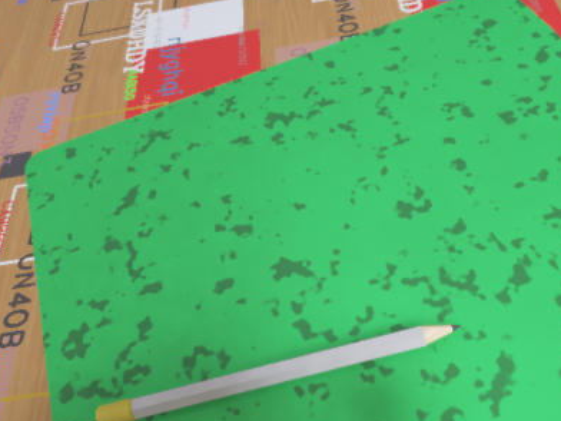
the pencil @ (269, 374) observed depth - 22.4 centimetres
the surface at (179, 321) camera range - 25.4 centimetres
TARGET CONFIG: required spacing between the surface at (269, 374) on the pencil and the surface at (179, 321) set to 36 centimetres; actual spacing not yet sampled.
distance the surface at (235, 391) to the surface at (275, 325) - 3.1 centimetres
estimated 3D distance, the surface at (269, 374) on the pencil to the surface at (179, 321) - 4.9 centimetres
